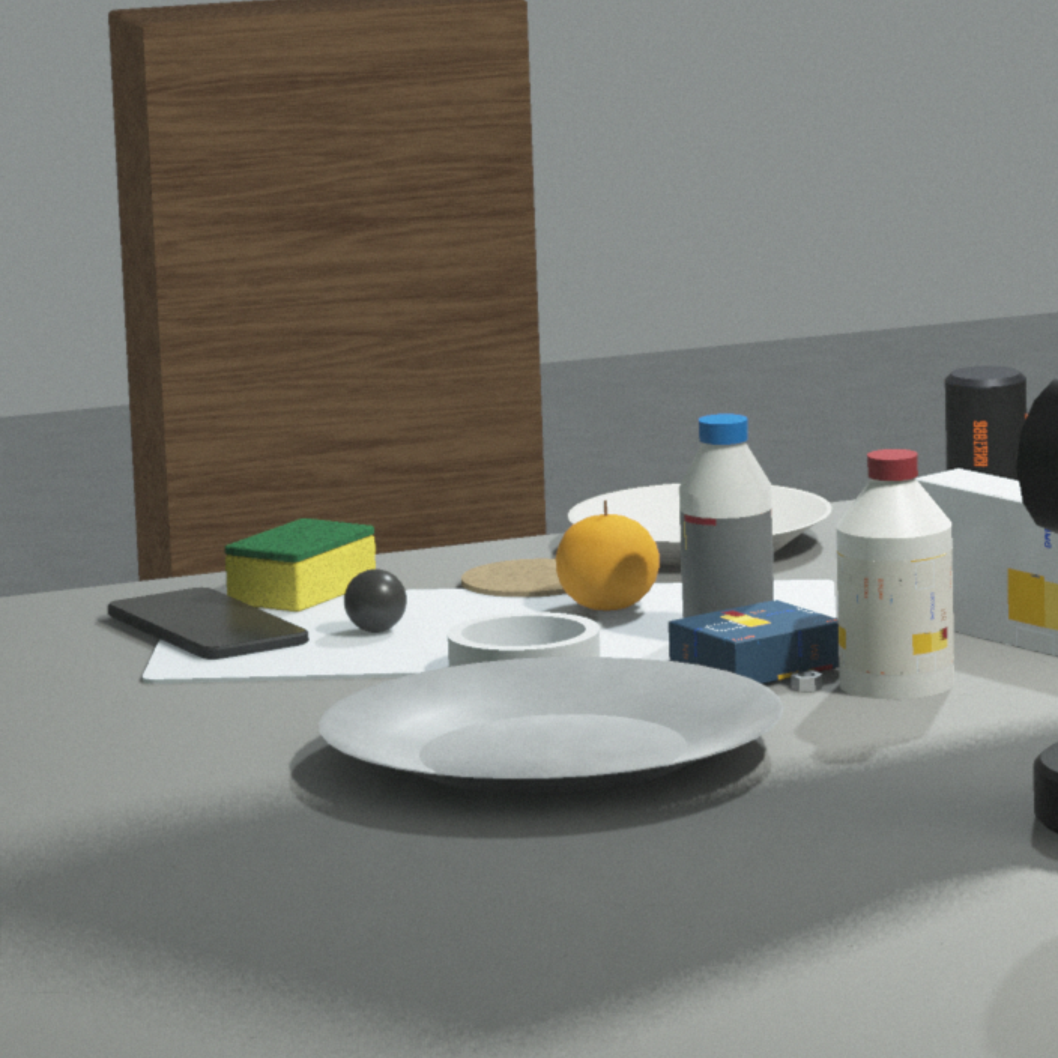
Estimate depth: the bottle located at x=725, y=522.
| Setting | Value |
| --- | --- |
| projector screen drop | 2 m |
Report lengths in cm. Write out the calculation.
True size ~ 5.6 cm
Edges: (679, 516), (771, 514)
Size in the image = sqrt((771 - 679)**2 + (516 - 514)**2) = 92 px
Focal length ~ 5080 px
Depth = focal length * true size / size in the image = 5080 * 5.6 / 92 = 309.2 cm
